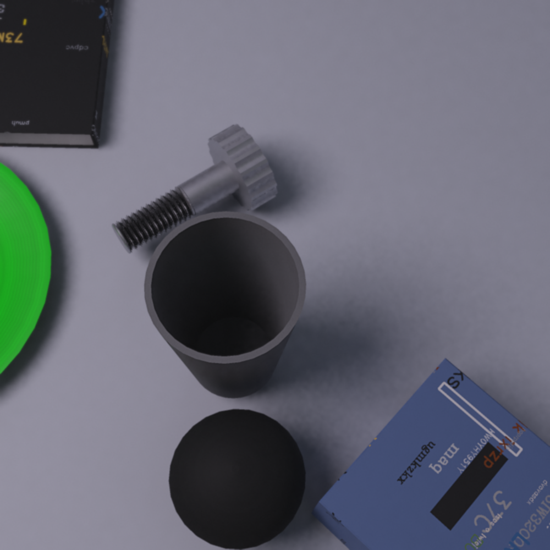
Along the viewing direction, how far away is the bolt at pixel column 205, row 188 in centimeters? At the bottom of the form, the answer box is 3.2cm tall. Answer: Around 45.4cm
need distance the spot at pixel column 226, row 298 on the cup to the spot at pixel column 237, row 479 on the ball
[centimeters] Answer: Around 10.6cm
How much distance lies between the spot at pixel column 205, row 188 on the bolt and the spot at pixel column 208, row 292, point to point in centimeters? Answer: Around 6.6cm
